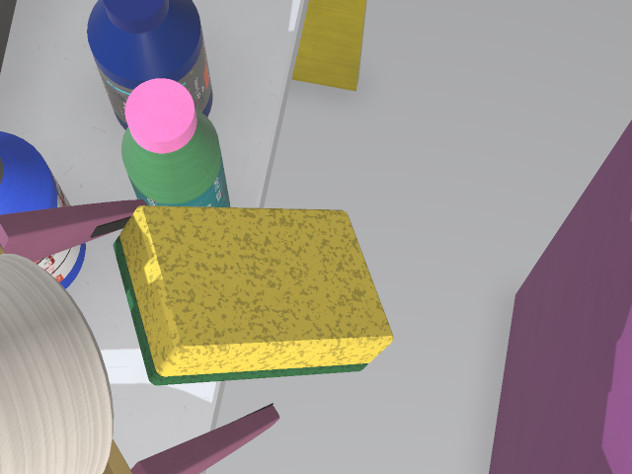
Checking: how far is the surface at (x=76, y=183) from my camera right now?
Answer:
66.7 centimeters
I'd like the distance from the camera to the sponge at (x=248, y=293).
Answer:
45 centimeters
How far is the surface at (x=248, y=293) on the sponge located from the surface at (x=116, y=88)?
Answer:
20.5 centimeters
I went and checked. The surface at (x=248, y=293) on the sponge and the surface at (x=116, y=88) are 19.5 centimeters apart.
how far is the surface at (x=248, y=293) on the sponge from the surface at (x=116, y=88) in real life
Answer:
19.5 centimeters
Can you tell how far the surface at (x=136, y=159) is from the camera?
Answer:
52.1 centimeters
